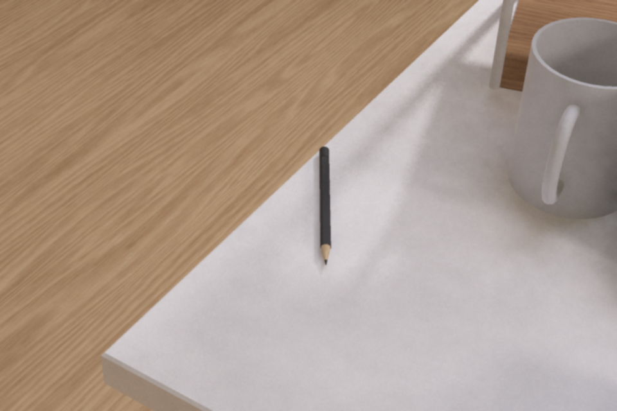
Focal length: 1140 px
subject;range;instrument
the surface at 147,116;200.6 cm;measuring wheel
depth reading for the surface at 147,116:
200.6 cm
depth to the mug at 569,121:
67.8 cm
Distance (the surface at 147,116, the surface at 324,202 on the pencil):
131.2 cm
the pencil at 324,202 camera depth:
73.7 cm
